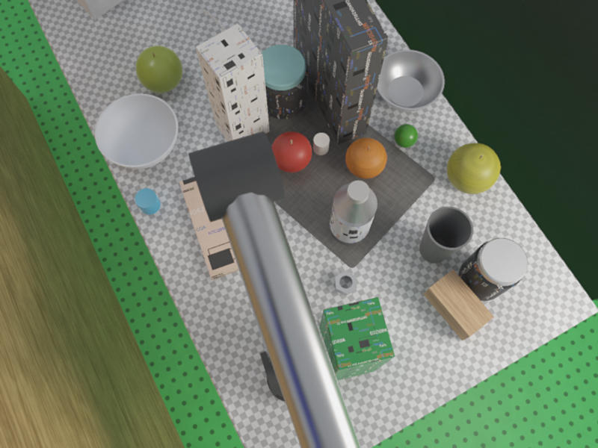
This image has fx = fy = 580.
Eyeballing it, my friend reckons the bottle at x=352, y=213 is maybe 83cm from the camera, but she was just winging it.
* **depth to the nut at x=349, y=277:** 90cm.
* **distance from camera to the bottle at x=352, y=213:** 81.9cm.
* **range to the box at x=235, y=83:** 81cm.
